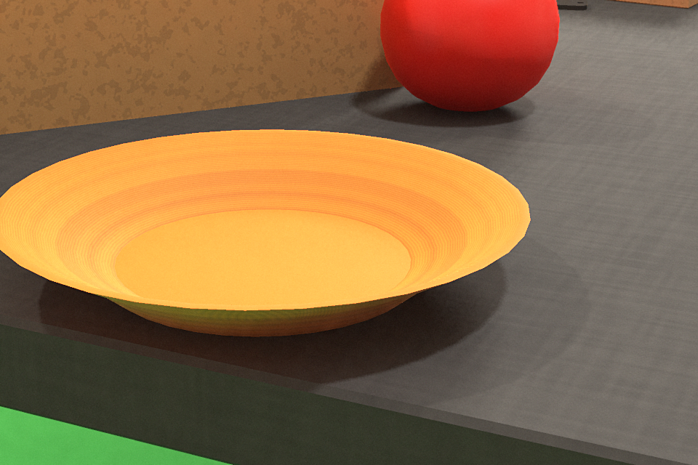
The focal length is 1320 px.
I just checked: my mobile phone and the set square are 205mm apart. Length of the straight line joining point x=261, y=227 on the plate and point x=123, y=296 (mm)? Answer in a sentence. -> The distance from point x=261, y=227 on the plate to point x=123, y=296 is 105mm.
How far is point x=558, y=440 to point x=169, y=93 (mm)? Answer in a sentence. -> The distance from point x=558, y=440 to point x=169, y=93 is 309mm.
